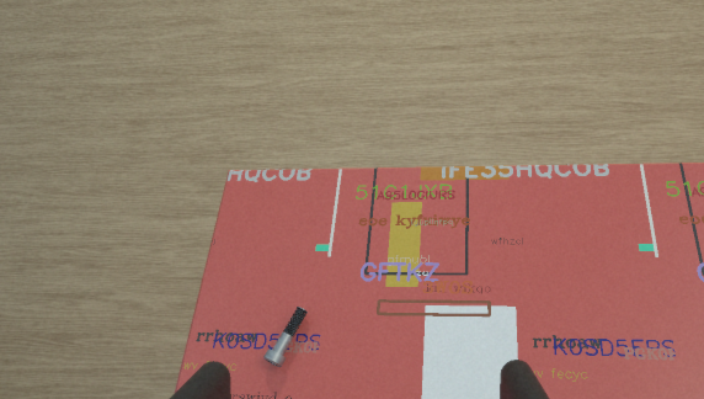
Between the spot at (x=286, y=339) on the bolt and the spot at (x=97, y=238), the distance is 40.6 inches.
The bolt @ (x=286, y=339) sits 10.4 inches from the camera.
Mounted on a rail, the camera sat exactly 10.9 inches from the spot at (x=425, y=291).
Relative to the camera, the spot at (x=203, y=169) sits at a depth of 49.4 inches.
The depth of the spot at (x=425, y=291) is 10.9 inches.
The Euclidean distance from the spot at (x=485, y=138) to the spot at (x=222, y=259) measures 36.6 inches.
